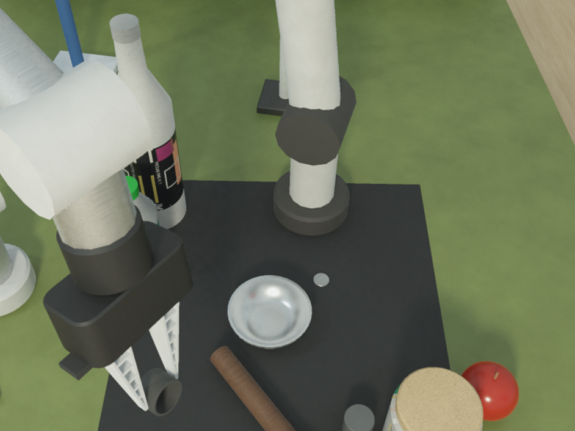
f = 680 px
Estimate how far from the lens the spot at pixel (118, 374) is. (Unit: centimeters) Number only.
52.9
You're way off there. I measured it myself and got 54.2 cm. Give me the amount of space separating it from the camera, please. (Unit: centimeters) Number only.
54.2
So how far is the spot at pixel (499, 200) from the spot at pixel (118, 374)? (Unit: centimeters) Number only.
63.9
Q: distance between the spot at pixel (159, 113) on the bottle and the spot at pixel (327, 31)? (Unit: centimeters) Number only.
21.9
